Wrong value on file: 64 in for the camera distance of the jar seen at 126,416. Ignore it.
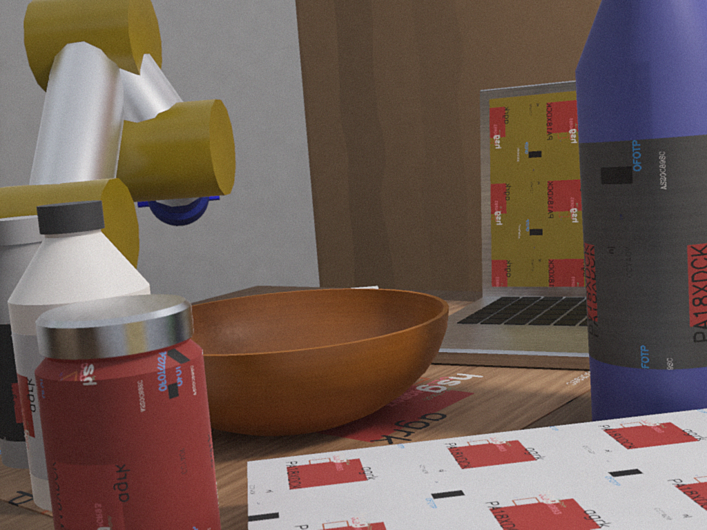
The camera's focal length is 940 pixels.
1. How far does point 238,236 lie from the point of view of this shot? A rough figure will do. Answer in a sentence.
It's 129 in away.
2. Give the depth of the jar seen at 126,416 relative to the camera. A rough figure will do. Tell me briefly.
Approximately 13 in.
